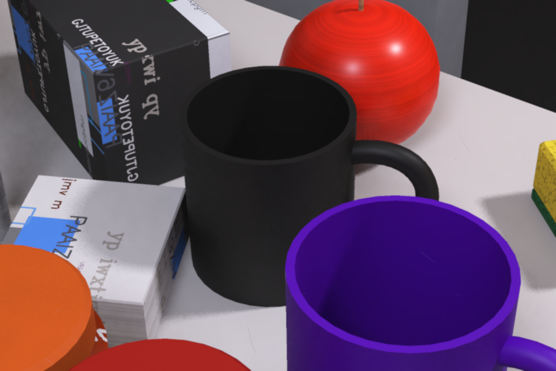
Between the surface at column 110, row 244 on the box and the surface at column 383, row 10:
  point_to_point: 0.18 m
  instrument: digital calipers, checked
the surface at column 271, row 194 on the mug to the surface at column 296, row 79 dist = 0.07 m
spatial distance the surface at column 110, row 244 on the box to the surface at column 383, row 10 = 0.18 m
